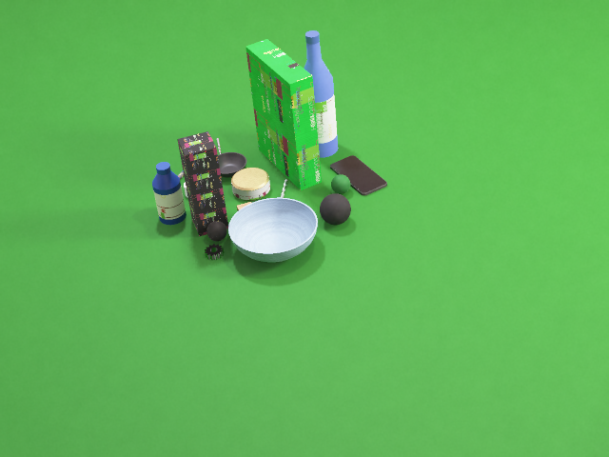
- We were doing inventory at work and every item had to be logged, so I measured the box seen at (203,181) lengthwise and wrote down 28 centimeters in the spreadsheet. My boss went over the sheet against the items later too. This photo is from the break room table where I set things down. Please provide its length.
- 28 centimeters
